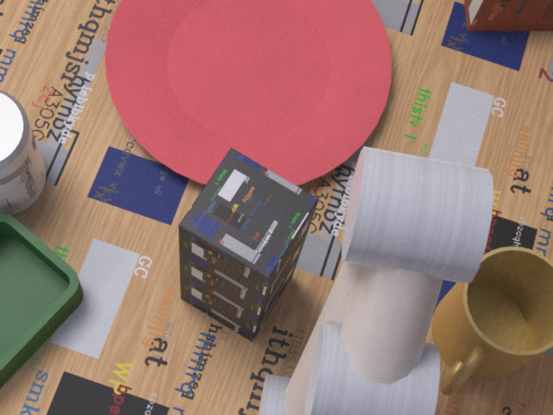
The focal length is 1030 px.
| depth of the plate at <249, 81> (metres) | 0.956 |
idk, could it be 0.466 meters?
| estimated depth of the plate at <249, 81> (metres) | 0.956 |
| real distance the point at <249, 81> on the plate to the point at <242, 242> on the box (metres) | 0.293 |
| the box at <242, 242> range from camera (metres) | 0.699 |
